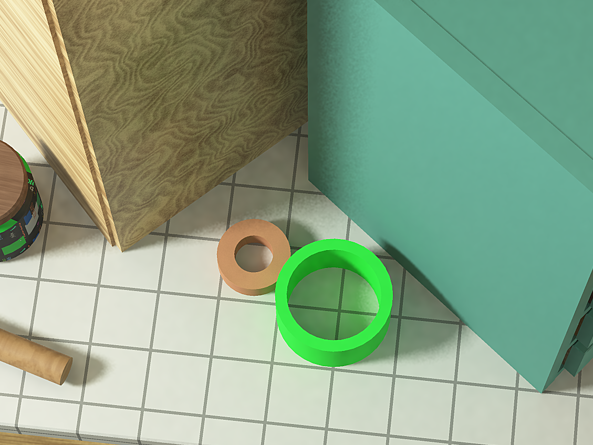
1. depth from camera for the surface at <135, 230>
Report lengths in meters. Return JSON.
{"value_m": 1.76}
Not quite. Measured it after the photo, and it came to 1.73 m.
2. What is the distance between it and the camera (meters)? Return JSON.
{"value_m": 1.73}
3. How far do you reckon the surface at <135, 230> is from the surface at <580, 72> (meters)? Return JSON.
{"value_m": 0.52}
